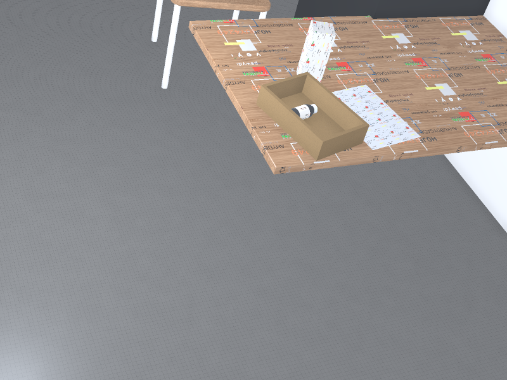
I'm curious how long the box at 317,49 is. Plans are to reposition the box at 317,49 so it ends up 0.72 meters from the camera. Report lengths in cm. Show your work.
Distance from the camera ≈ 263.4 cm
Opposite edges: (310, 73), (325, 22)
Apparent span = √((325 - 310)² + (73 - 22)²) = 53 px
Focal length ≈ 800 px
Actual span = distance from the camera · apparent span / focal length = 263.4 · 53 / 800 = 17.5 cm
